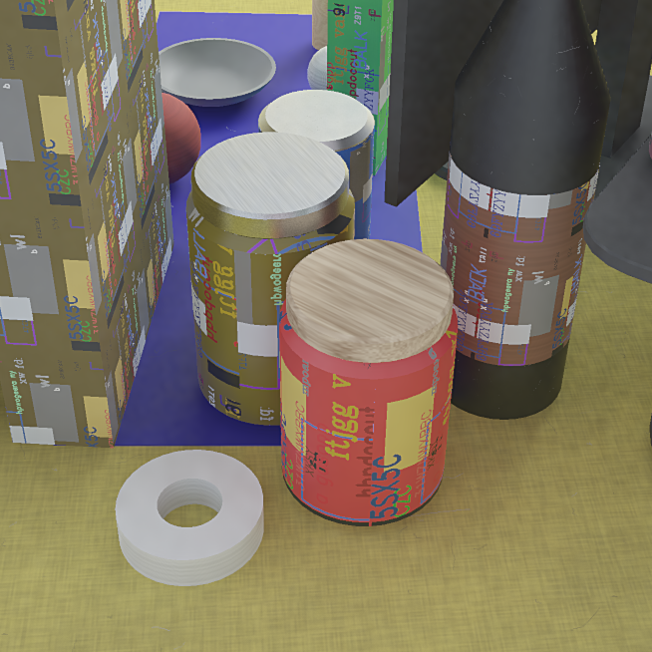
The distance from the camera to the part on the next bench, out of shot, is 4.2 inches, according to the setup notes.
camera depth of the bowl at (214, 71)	38.7 inches
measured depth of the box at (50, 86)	20.9 inches
